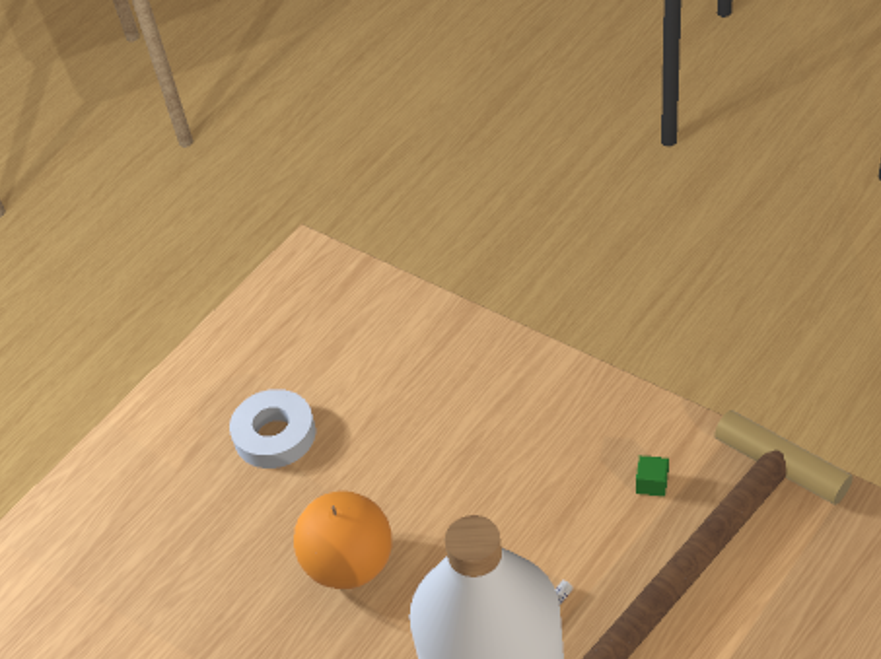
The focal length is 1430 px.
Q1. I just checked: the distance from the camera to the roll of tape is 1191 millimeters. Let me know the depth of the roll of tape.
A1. 1191 millimeters.

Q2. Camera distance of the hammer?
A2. 1072 millimeters.

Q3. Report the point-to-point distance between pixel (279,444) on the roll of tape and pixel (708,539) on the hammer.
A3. 360 millimeters.

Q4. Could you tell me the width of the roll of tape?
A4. 70 millimeters.

